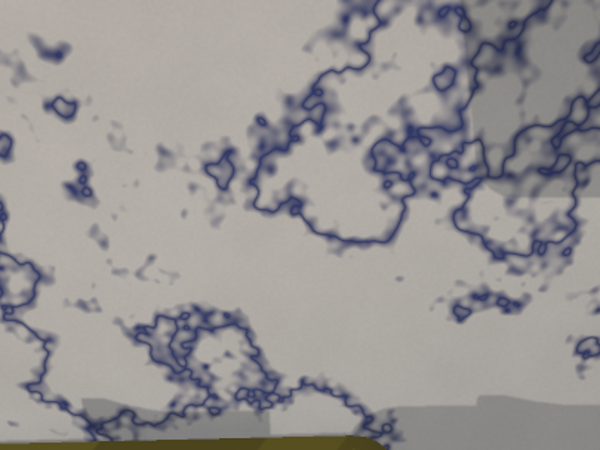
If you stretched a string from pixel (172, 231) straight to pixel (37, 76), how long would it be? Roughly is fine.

4 cm

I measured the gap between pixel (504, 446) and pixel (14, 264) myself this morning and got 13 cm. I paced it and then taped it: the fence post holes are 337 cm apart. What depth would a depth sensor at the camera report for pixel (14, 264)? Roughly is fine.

13 cm

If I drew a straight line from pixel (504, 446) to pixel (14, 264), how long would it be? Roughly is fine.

13 cm

